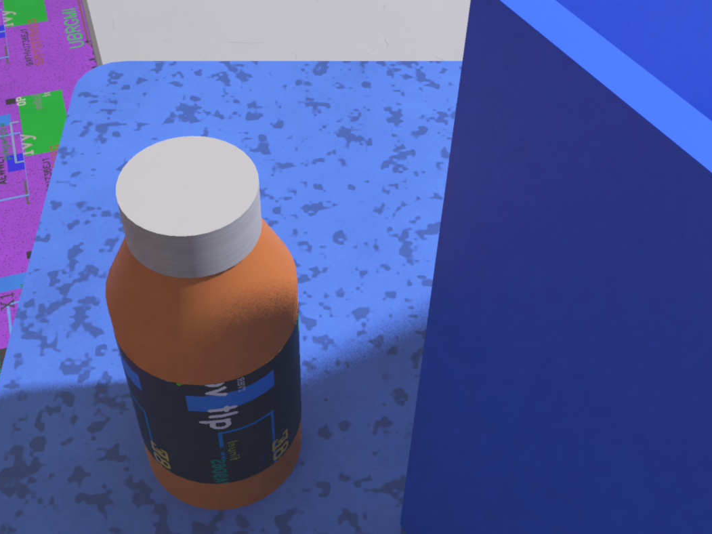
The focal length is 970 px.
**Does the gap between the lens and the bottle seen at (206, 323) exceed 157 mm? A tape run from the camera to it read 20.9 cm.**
Yes.

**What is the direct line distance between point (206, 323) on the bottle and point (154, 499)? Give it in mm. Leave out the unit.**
82

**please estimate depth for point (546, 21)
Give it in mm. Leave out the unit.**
131

